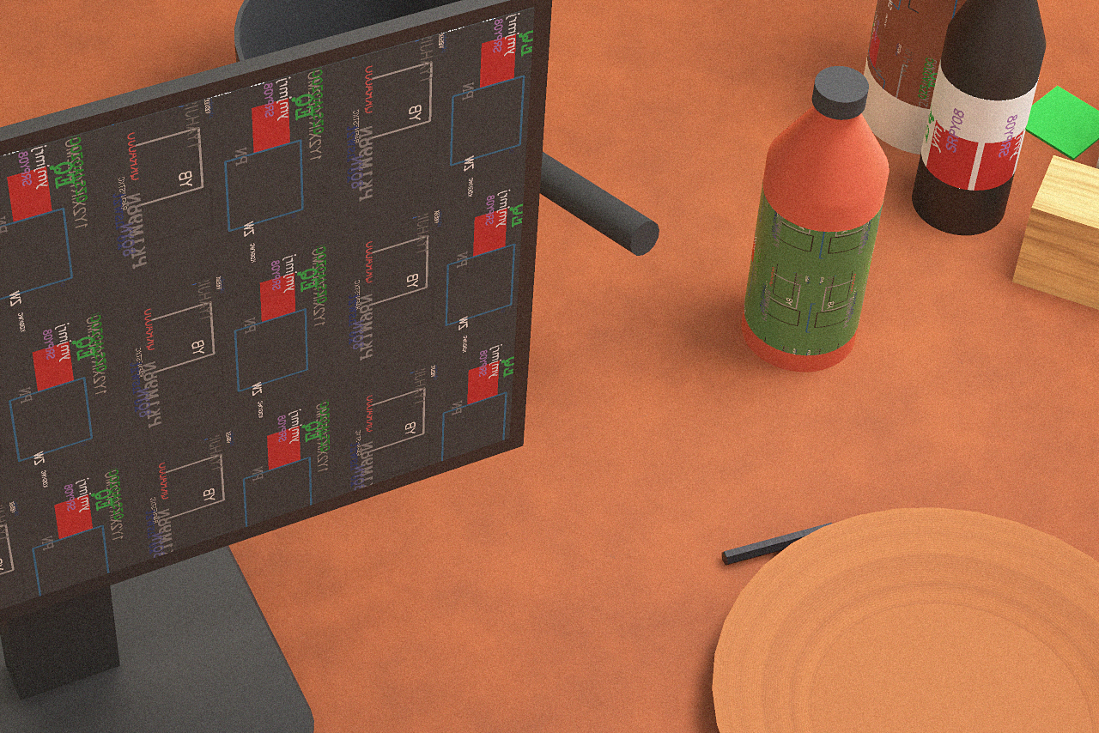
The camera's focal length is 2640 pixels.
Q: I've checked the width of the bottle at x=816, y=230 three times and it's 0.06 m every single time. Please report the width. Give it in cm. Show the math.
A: Real size = 6.0 cm (given)
No estimate is needed, so the answer is 6.0 cm.
